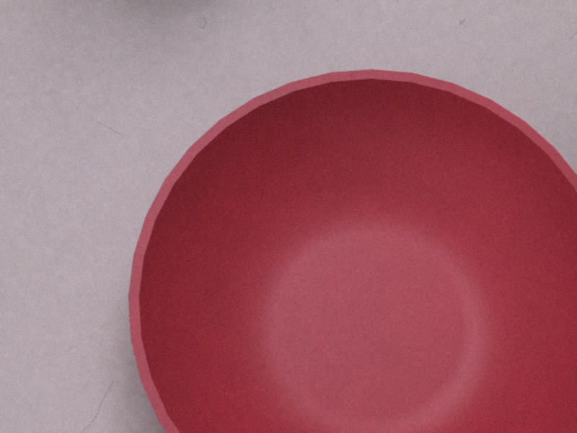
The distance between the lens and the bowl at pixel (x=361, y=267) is 44.6 centimetres.
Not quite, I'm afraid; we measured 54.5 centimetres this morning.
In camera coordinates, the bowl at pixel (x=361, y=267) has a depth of 54.5 centimetres.
